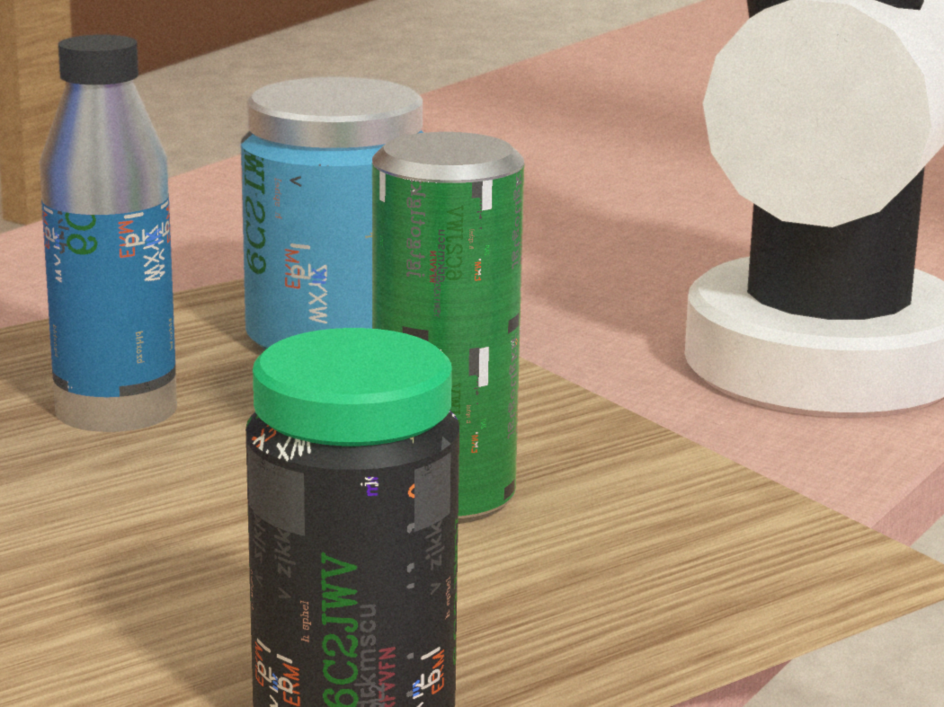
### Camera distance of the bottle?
It's about 76.9 cm away.

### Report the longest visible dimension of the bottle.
I'd put the bottle at 15.6 cm.

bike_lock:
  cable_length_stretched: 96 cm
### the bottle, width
Maybe 4.9 cm.

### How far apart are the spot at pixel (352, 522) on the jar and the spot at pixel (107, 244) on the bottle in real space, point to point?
The distance is about 26.6 cm.

